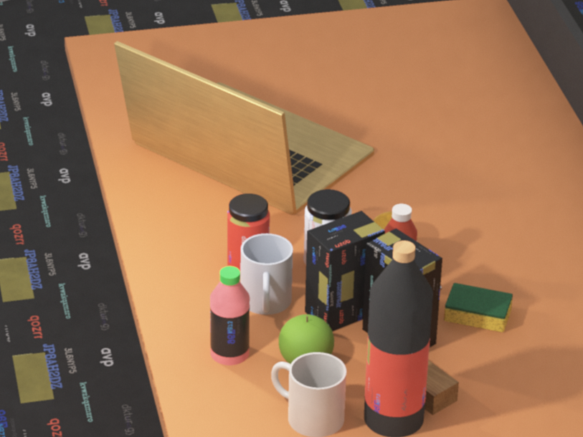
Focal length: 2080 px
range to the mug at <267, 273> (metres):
3.18
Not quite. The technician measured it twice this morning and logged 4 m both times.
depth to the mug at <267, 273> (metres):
4
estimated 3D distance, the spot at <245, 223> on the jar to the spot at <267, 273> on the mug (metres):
0.14
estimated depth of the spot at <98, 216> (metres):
6.17
